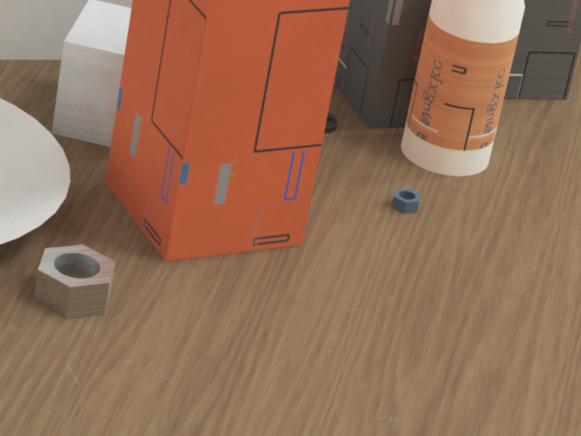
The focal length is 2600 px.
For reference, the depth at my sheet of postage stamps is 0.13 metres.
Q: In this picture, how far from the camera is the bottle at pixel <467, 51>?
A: 1.28 metres
